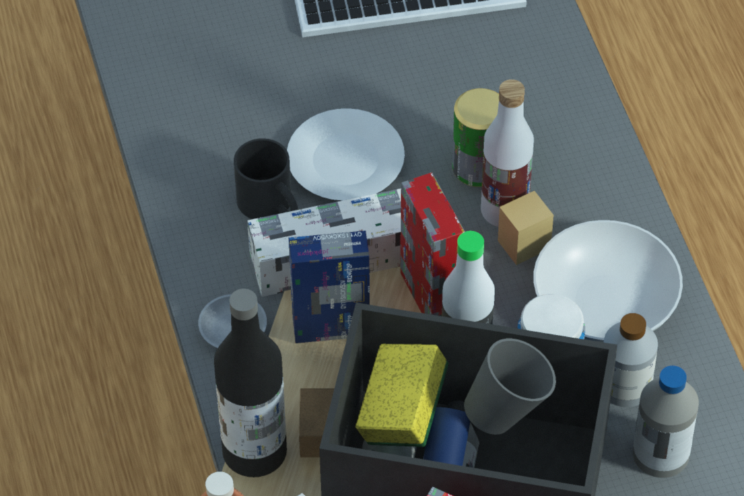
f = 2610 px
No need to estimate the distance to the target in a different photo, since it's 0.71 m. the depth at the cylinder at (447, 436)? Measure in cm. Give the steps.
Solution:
Physical size ≈ 6.2 cm
Opposite edges: (442, 462), (452, 408)
Apparent size = √((452 - 442)² + (462 - 408)²) = 55 px
Distance = focal length · physical size / apparent size = 2610 · 6.2 / 55 = 294.2 cm
